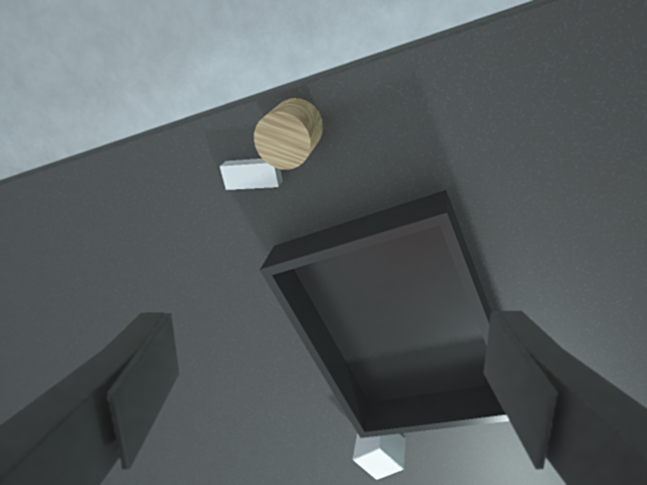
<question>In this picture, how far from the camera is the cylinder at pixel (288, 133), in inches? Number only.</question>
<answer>11.9</answer>
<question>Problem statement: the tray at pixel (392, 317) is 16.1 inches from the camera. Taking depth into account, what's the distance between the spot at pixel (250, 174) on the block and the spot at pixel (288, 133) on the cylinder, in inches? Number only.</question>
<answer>2.6</answer>
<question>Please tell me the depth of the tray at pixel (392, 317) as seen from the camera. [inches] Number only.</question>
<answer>16.1</answer>
